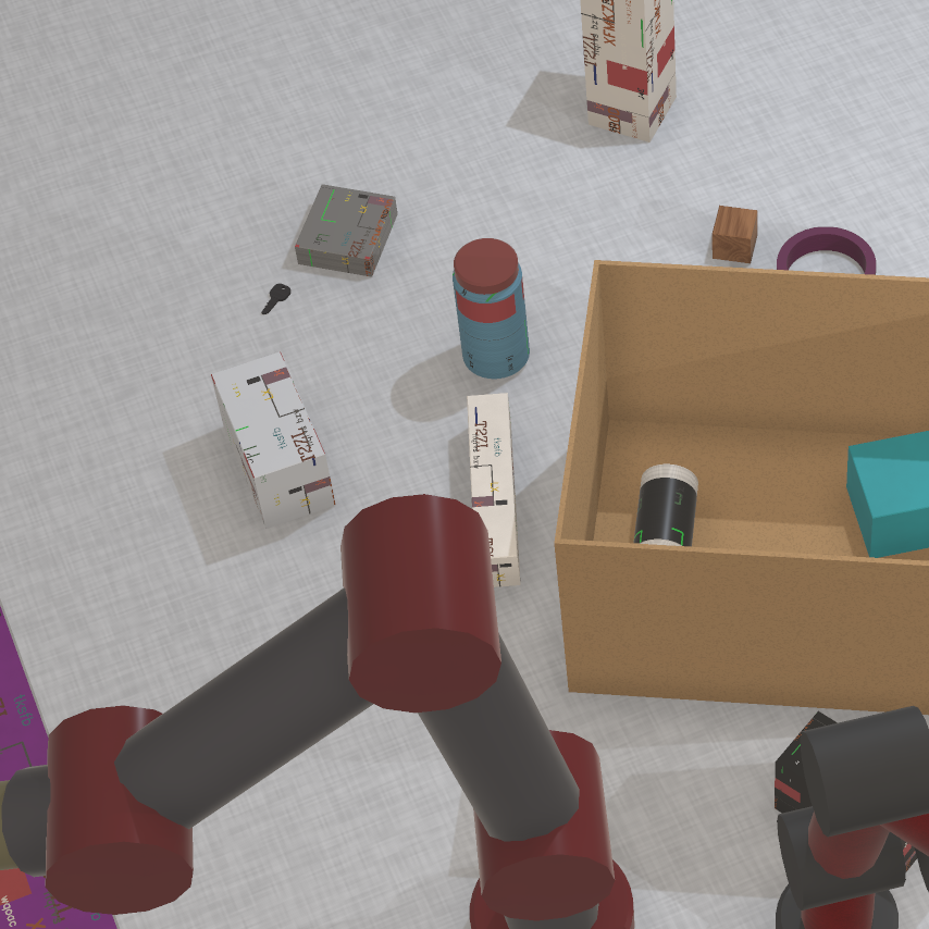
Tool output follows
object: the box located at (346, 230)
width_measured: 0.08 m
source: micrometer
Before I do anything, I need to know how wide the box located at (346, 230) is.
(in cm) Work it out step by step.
Physical size ≈ 8.0 cm (your figure)
So the width is 8.0 cm.
